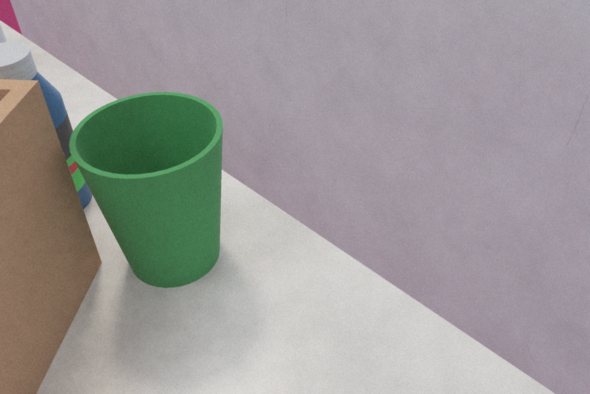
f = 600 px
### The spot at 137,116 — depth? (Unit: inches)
The distance between the lens and the spot at 137,116 is 12.8 inches.

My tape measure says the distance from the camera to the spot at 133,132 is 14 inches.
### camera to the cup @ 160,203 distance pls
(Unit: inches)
Seen from the camera, the cup @ 160,203 lies at a depth of 12 inches.

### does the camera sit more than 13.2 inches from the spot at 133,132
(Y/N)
Y.

